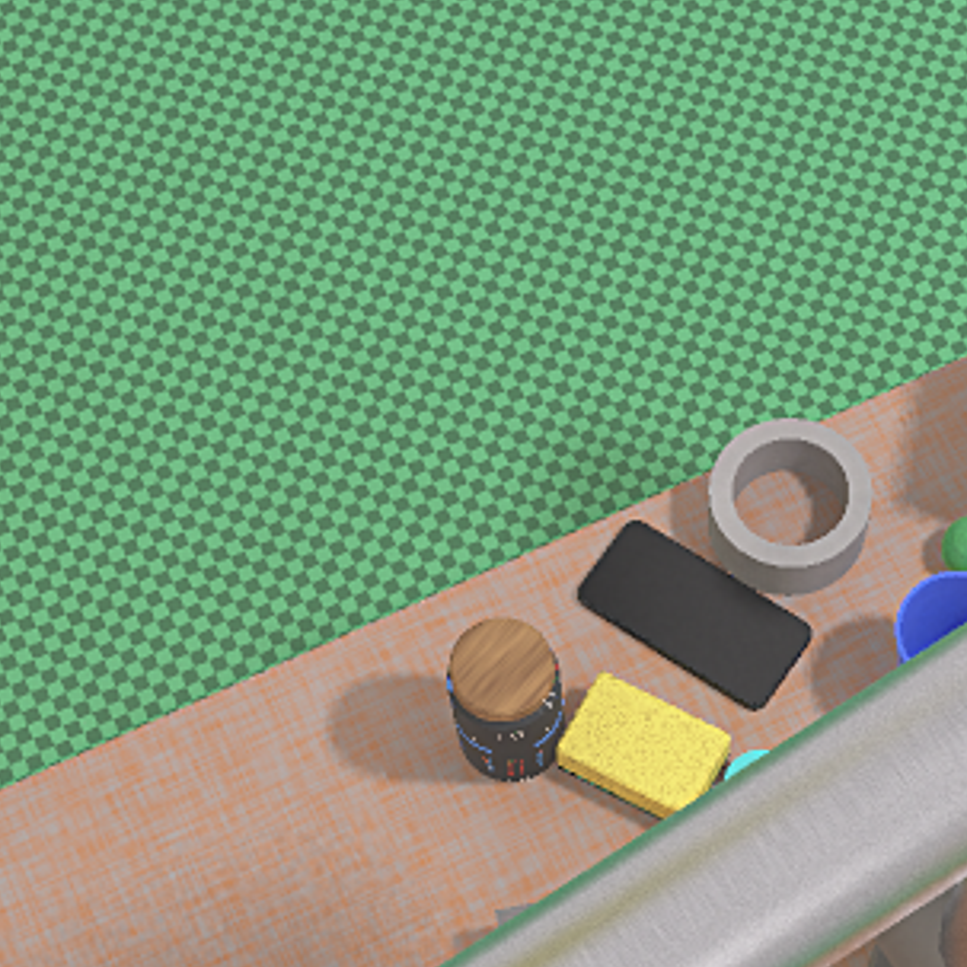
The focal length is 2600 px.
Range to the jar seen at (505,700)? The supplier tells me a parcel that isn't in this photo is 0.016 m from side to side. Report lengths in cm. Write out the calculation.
Real size ≈ 6.5 cm
Edges: (453, 706), (561, 694)
Size in the image = sqrt((561 - 453)^2 + (706 - 694)^2) = 109 px
Distance from the camera = focal length * real size / size in the image = 2600 * 6.5 / 109 = 155.0 cm
